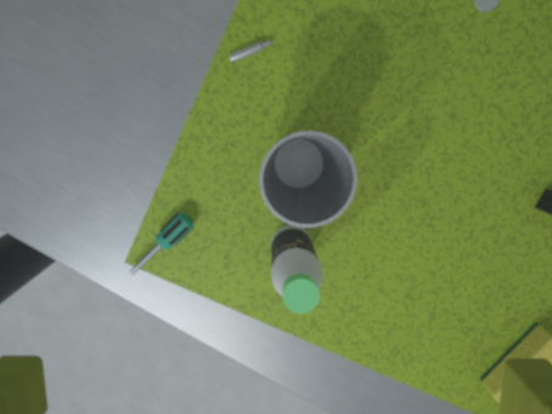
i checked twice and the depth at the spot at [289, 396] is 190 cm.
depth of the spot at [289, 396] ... 190 cm
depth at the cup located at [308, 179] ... 59 cm
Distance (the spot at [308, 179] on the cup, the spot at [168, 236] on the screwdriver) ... 19 cm
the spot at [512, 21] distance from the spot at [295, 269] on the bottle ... 40 cm
